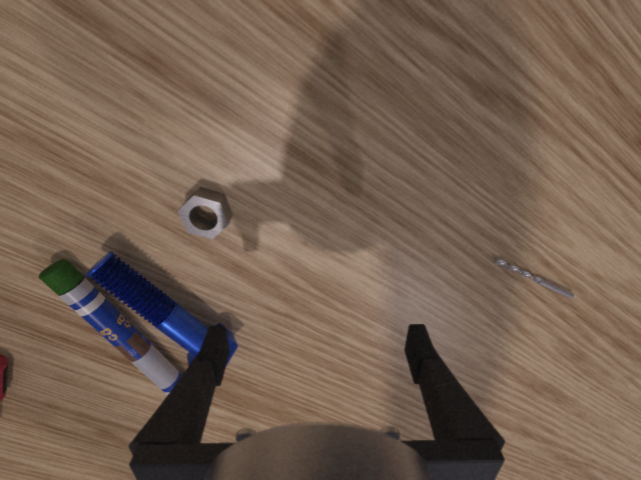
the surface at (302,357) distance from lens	0.21 meters
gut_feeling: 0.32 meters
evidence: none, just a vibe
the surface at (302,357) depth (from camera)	0.21 meters
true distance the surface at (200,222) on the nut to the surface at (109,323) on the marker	0.08 meters
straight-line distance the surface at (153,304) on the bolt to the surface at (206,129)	0.09 meters
